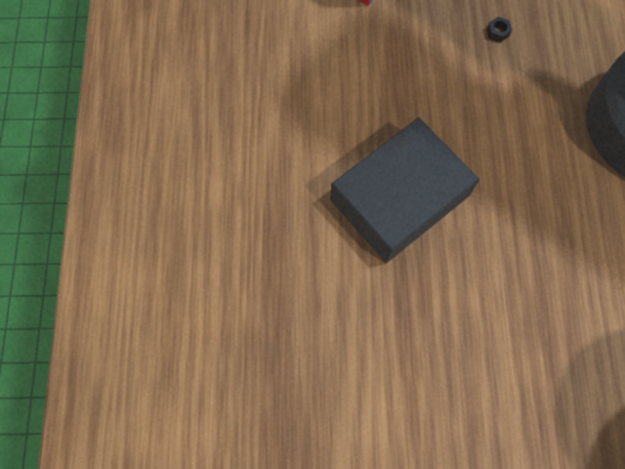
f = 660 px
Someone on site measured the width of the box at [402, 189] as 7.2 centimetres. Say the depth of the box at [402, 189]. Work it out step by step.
Physical size ≈ 7.2 cm, as given
Edge pixels: (354, 227), (450, 149)
Size in the image = √((450 − 354)² + (227 − 149)²) = 124 px
Depth = focal length × physical size / size in the image = 660 × 7.2 / 124 = 38.3 cm
